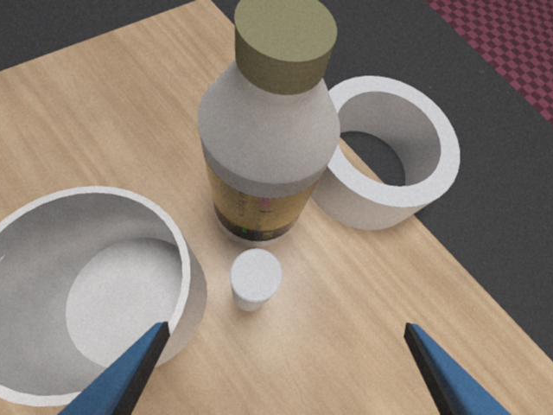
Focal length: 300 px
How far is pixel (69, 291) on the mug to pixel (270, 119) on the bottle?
166 mm
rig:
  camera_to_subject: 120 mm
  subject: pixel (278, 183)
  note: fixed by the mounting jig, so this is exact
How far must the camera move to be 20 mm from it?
100 mm
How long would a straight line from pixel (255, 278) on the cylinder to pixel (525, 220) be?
259 mm
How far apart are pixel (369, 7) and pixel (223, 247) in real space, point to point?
310 mm
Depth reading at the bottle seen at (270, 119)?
104 mm
